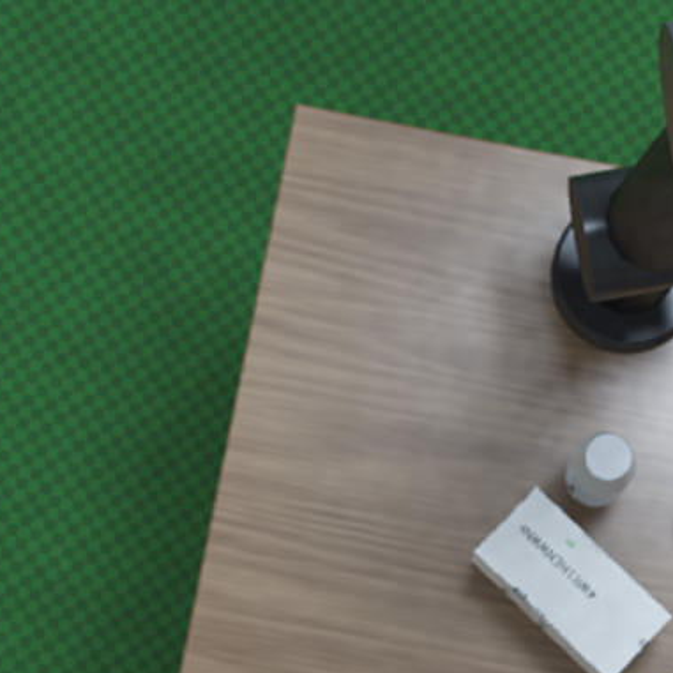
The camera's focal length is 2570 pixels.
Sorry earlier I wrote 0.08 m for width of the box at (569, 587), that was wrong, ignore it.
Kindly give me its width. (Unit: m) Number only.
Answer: 0.06
